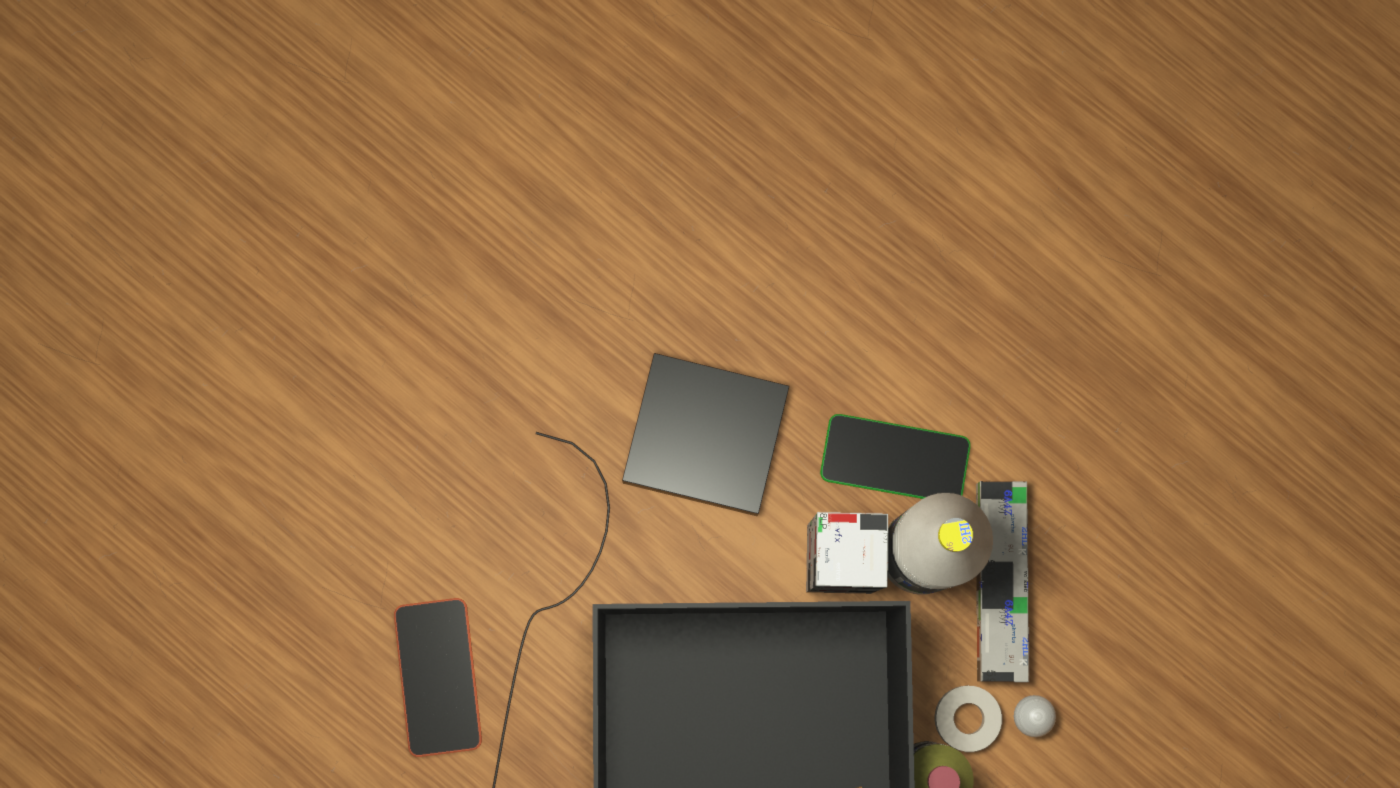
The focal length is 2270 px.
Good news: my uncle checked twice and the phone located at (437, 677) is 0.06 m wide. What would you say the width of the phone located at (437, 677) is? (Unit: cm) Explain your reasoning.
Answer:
Real size = 6.0 cm (given)
There's nothing to calculate: the width is 6.0 cm.
